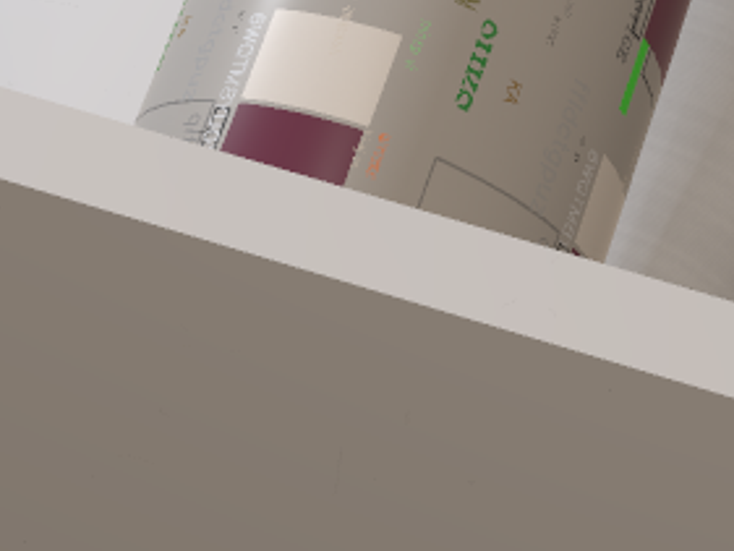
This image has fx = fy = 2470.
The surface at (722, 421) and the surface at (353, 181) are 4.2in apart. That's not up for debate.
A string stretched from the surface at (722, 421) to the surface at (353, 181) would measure 4.2in.
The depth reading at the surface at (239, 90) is 13.8in.
